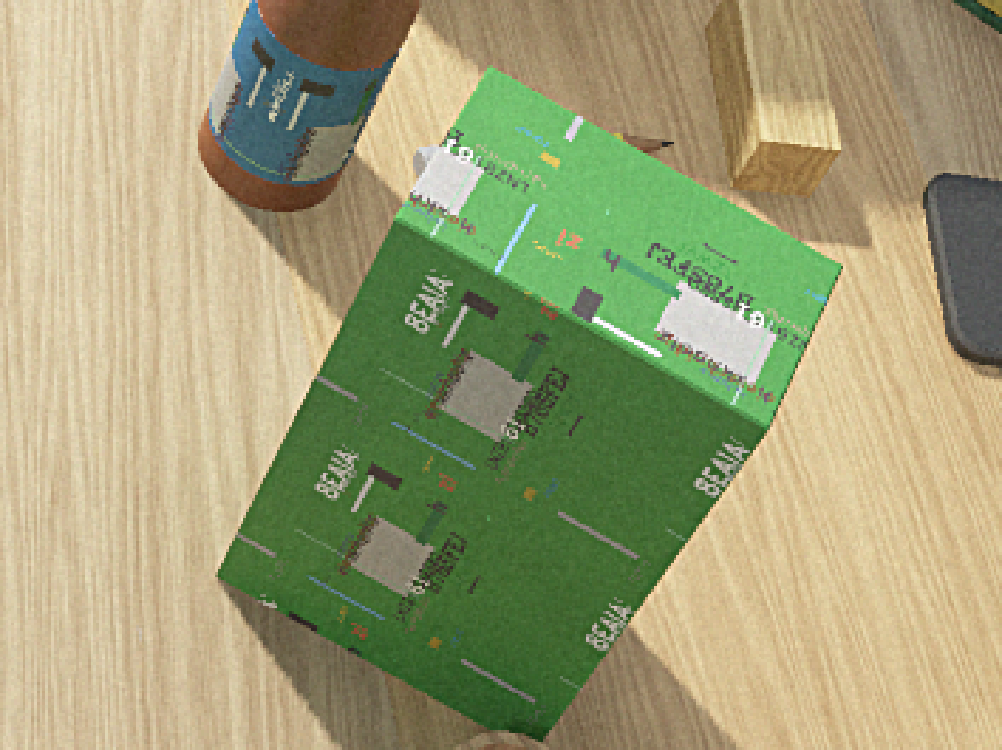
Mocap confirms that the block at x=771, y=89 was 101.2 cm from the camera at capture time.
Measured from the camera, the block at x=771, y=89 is 101.2 cm away.
